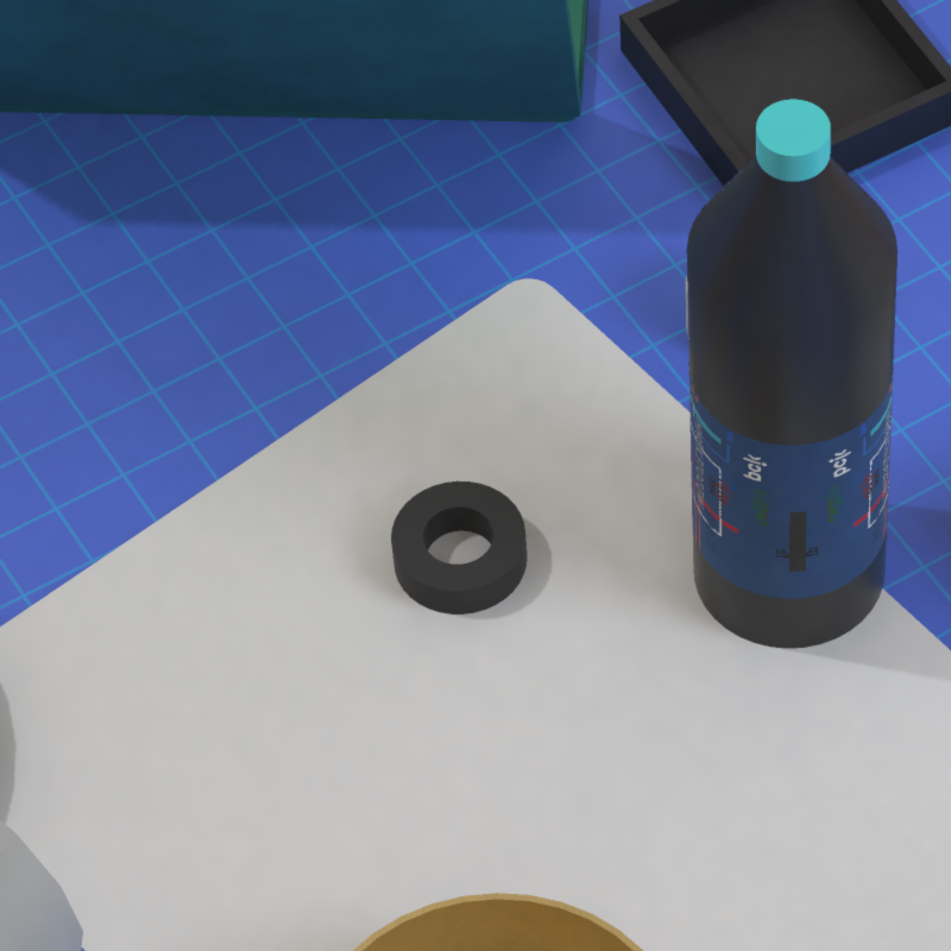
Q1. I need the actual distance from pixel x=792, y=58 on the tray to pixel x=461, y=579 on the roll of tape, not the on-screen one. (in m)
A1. approx 0.36 m

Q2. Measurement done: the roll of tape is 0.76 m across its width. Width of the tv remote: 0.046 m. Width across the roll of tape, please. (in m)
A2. It looks closer to 0.06 m, so I'd double-check that 0.76 m.

